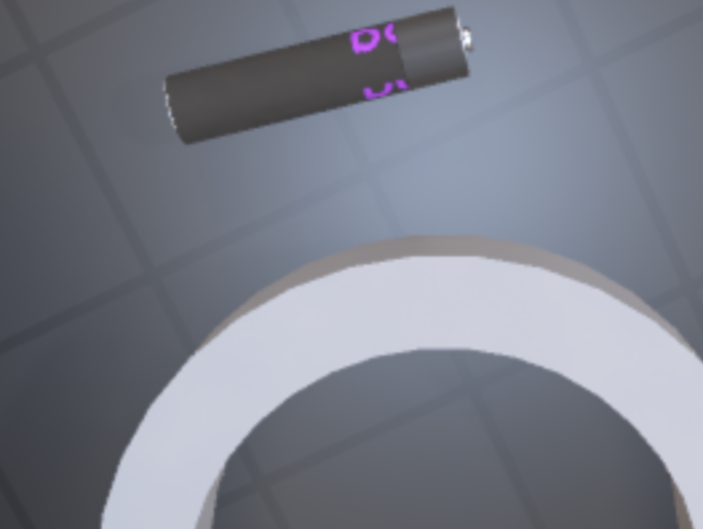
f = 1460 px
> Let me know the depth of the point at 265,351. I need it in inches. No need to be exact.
~8 inches
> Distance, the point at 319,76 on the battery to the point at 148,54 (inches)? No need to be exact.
~1 inch
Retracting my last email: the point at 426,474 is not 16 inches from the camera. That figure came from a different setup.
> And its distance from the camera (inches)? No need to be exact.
~9 inches
